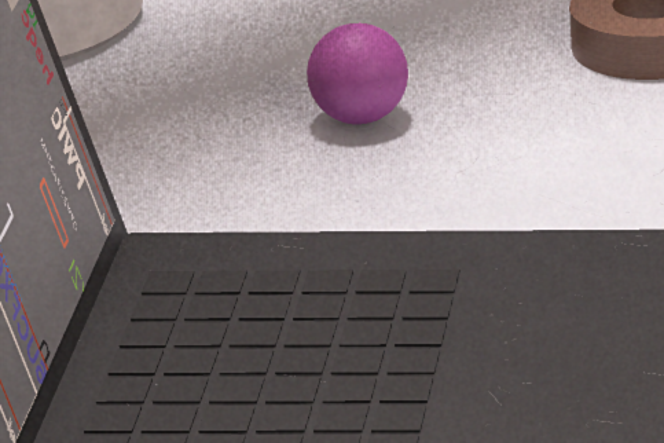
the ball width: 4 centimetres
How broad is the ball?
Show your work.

Real span = 4.0 cm (your figure)
So the width is 4.0 cm.
